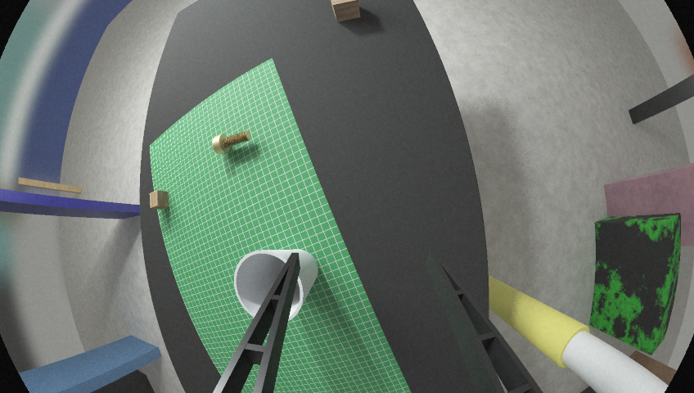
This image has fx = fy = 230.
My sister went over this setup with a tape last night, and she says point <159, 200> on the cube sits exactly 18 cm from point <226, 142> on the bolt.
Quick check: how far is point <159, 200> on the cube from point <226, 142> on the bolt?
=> 18 cm.
